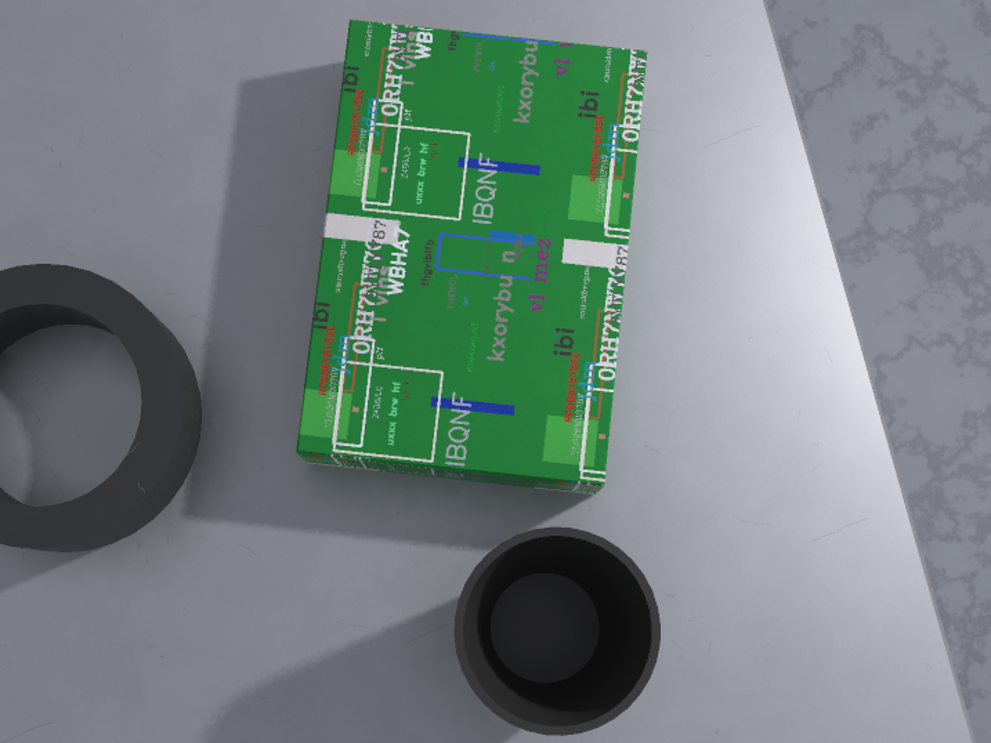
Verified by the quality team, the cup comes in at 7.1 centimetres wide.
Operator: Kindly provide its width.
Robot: 7.1 centimetres.
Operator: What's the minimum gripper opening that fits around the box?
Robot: About 11.8 centimetres.
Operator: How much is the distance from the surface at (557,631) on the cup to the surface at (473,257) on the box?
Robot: About 15.6 centimetres.
